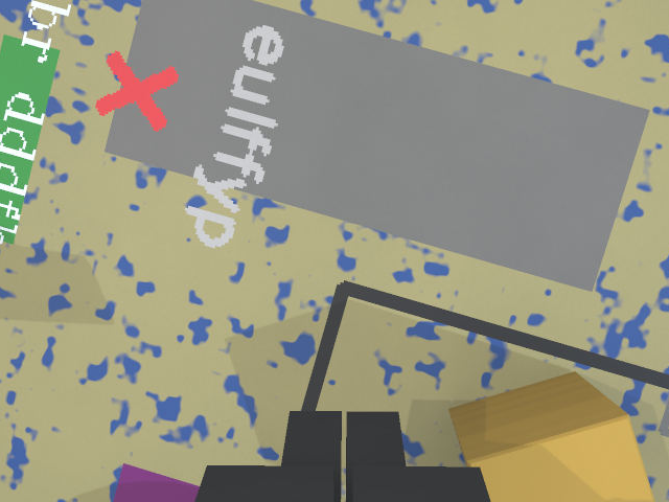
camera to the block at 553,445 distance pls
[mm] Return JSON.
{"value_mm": 121}
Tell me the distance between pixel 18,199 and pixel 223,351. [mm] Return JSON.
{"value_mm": 69}
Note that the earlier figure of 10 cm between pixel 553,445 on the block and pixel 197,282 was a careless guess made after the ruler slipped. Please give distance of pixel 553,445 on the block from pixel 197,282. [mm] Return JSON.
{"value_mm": 96}
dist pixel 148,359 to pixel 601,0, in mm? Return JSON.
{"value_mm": 151}
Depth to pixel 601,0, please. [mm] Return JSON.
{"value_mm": 147}
